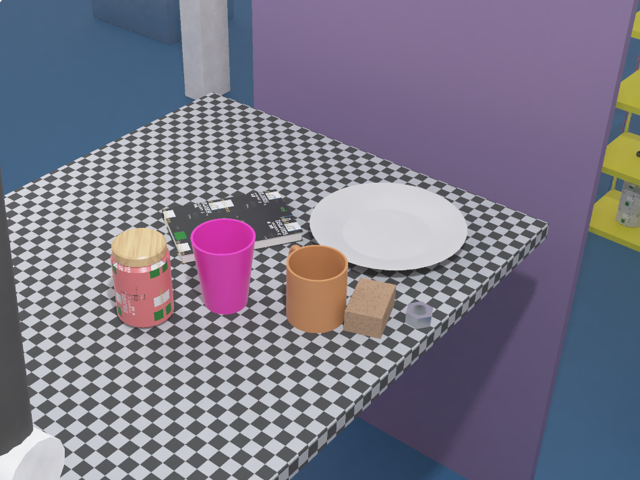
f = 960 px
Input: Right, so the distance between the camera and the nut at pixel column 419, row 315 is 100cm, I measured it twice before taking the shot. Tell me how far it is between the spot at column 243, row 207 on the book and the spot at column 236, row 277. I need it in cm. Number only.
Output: 19.3
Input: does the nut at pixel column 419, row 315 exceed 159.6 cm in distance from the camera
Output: no
